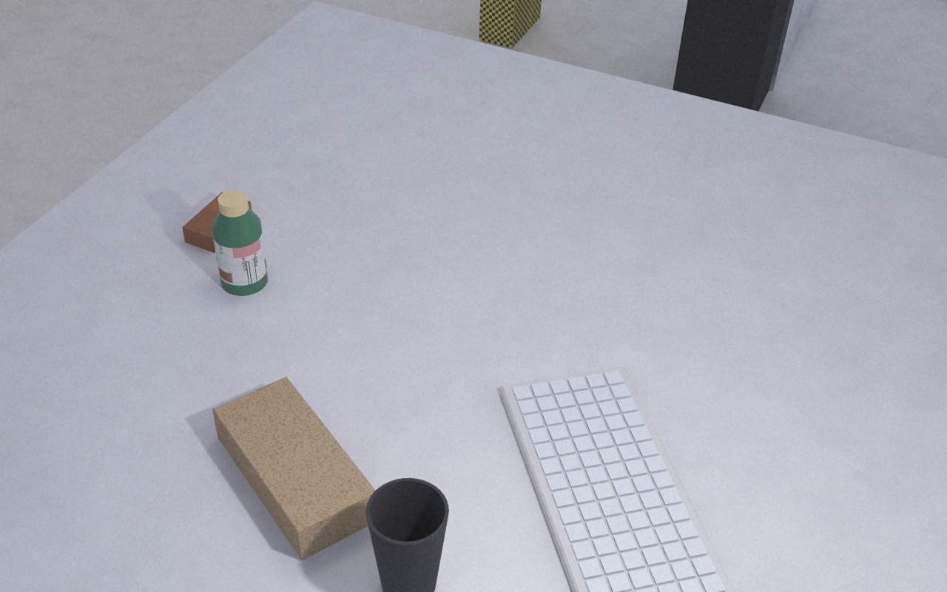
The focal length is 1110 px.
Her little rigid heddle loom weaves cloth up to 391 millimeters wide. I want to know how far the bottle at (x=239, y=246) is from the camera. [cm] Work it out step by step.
Physical span ≈ 5.0 cm
Edges: (215, 246), (262, 239)
Span in pixels = sqrt((262 - 215)^2 + (246 - 239)^2) = 48 px
Distance from the camera = focal length * physical span / span in pixels = 1110 * 5.0 / 48 = 115.6 cm
